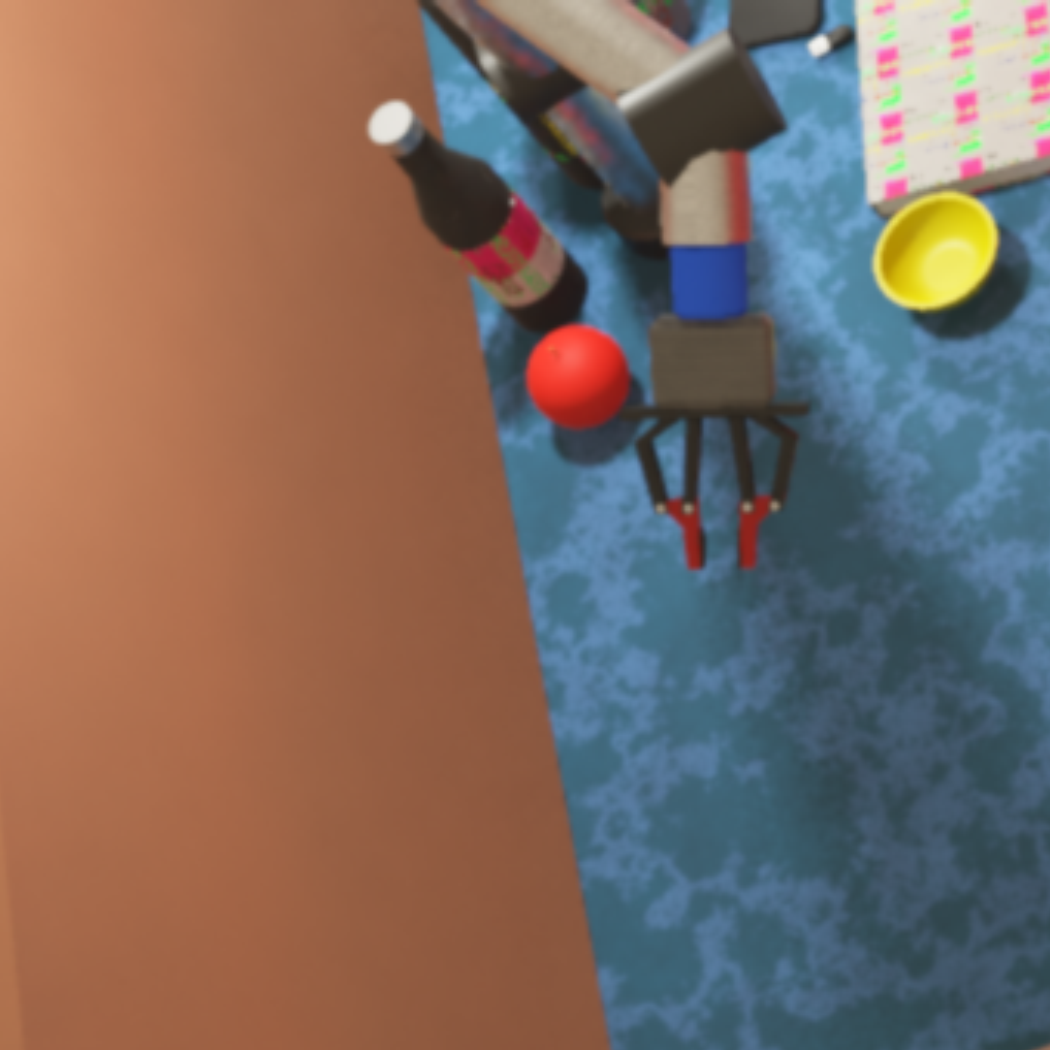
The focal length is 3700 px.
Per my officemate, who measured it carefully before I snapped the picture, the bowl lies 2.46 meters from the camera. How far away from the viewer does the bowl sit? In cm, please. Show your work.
Distance ≈ 246.0 cm (from the question)
There's nothing to calculate: the depth is 246.0 cm.
